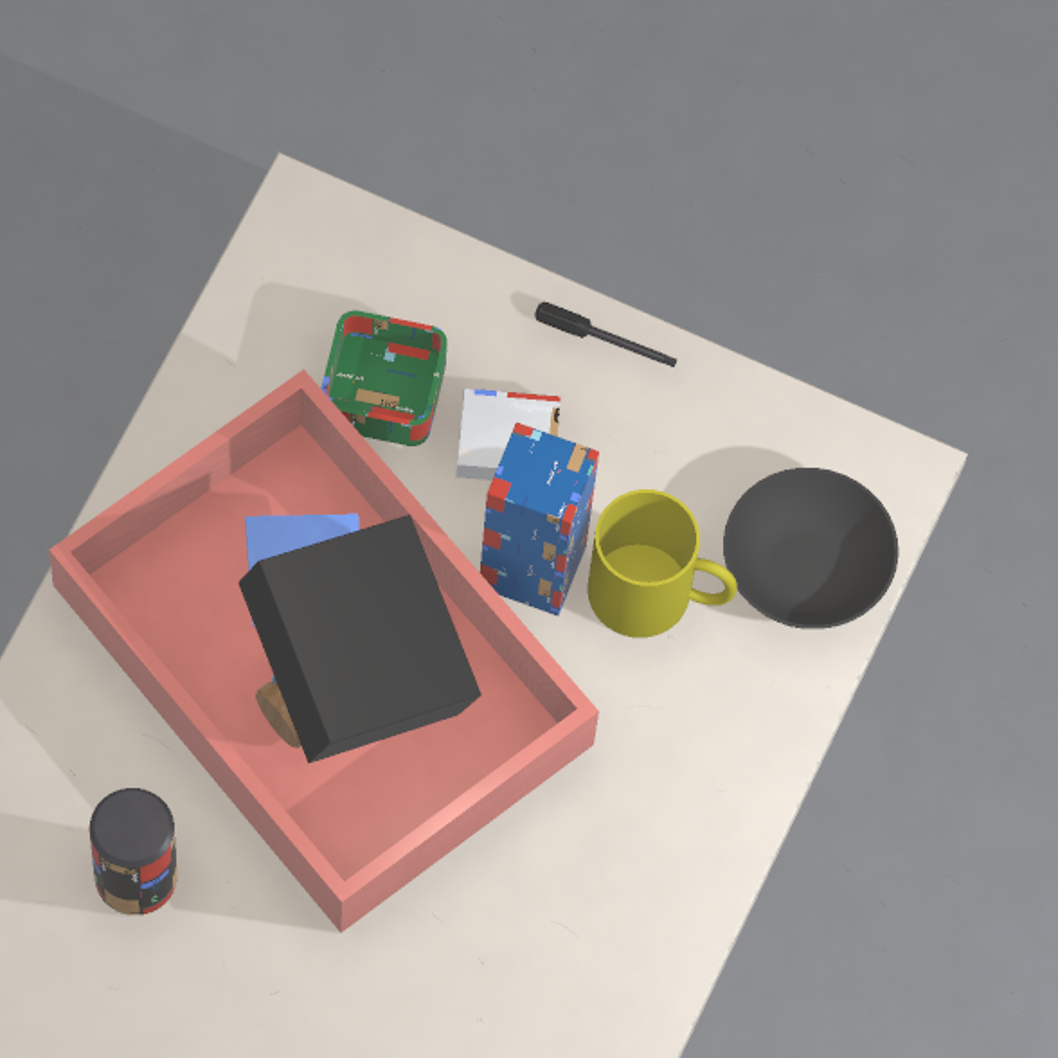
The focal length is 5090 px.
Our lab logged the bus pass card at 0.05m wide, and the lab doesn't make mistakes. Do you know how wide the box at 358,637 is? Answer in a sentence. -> In reality, the box at 358,637 is 0.15m wide.
